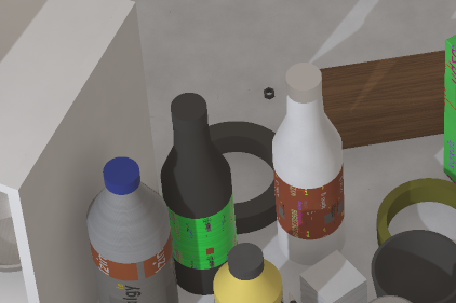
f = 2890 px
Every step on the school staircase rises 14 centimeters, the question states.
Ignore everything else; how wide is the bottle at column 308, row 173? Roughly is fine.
6 centimeters

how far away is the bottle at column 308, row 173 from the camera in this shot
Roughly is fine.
247 centimeters

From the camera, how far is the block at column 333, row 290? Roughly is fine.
251 centimeters

